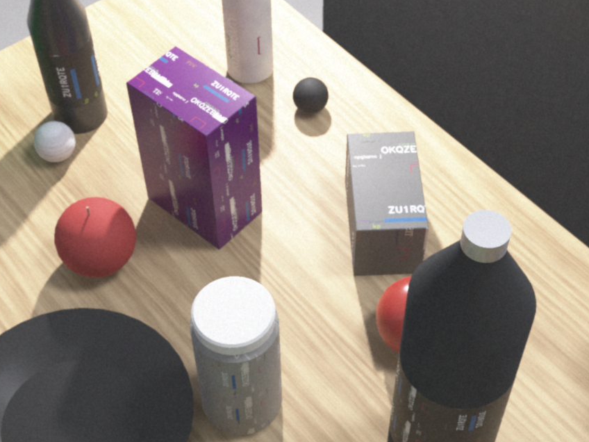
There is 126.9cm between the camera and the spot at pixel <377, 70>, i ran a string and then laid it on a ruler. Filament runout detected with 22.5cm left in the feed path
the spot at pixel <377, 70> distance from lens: 126.9cm
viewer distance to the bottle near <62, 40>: 83.8cm
